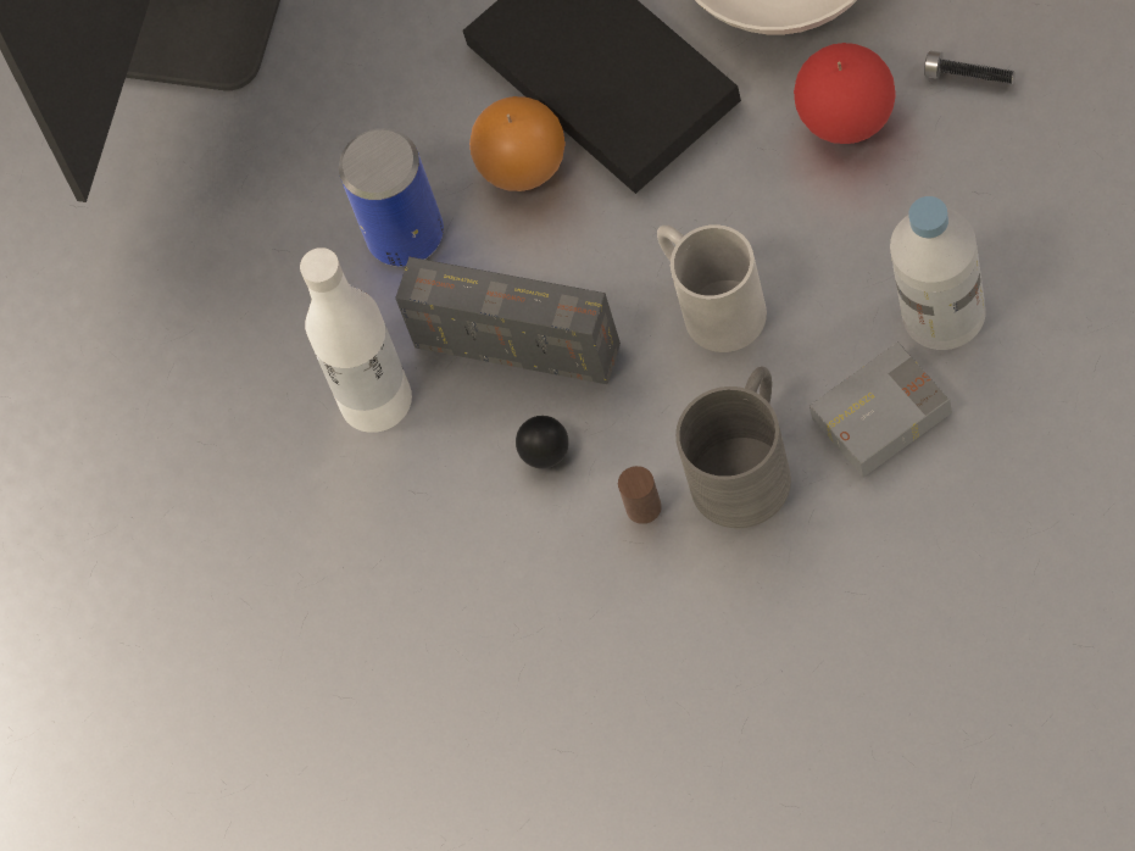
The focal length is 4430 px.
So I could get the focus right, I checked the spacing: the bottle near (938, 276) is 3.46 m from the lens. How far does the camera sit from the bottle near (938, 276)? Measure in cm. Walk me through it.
Distance ≈ 346.0 cm (your figure)
So the depth is 346.0 cm.
